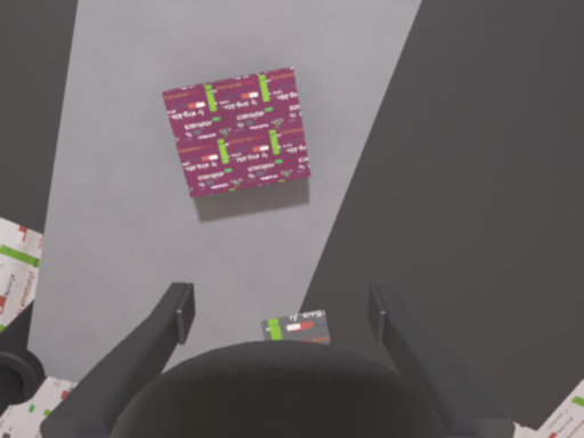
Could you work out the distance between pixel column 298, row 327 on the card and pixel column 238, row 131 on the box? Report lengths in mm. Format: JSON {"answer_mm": 279}
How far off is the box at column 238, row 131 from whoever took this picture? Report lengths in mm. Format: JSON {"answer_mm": 428}
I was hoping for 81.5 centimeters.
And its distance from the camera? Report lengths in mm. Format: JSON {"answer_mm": 428}
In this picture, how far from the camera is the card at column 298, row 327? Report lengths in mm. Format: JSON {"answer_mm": 570}
